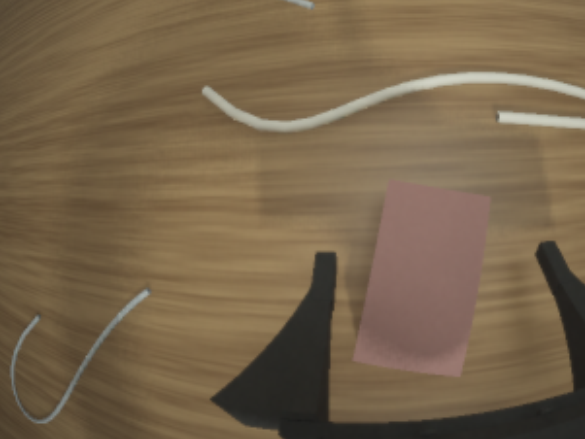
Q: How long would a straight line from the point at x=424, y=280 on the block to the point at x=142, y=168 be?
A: approx. 7.5 inches
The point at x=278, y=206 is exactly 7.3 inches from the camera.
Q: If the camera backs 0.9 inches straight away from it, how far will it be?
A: 8.2 inches
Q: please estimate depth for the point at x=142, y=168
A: approx. 8.5 inches
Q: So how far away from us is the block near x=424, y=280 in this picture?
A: approx. 5.2 inches
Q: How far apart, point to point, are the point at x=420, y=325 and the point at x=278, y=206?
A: approx. 3.8 inches
